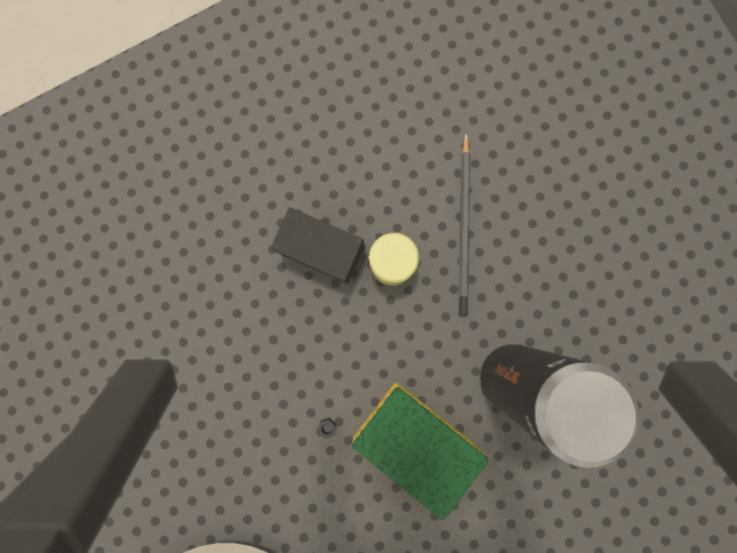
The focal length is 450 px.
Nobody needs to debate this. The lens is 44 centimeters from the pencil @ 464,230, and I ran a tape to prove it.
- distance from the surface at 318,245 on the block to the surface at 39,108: 33.6 centimeters
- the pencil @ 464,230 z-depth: 44 centimeters
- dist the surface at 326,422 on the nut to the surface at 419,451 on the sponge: 9.1 centimeters
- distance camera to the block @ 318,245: 40 centimeters
